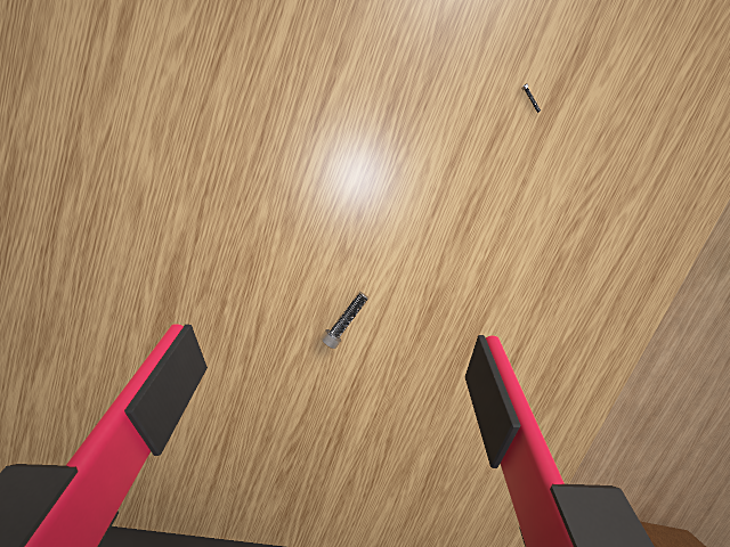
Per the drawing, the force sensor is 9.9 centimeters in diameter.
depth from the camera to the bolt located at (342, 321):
24.6 centimeters
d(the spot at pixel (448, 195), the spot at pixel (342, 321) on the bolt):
12.9 centimeters
